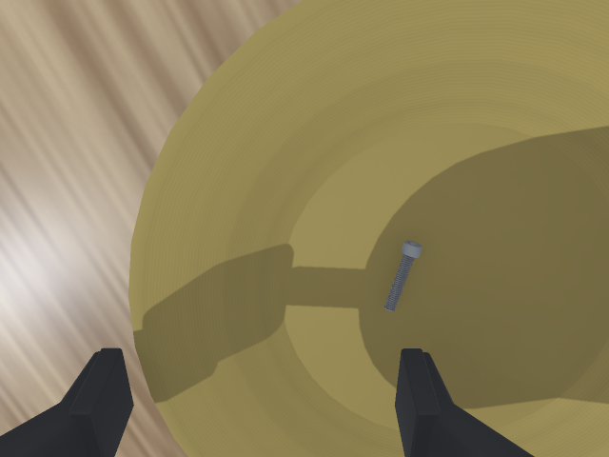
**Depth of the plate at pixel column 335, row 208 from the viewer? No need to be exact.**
5 inches

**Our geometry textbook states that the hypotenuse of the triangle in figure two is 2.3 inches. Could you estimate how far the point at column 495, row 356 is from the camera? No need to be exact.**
5 inches

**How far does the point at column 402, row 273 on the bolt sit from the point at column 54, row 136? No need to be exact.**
4 inches

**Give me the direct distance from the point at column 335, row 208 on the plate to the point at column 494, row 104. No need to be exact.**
2 inches

